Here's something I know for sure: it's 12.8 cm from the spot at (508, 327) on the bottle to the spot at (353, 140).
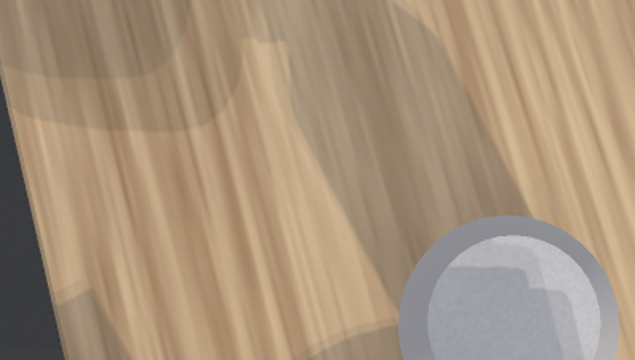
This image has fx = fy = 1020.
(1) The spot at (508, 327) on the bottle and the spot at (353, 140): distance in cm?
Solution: 12.8 cm
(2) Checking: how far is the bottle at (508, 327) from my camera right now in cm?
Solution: 17.3 cm
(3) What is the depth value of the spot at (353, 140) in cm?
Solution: 29.3 cm
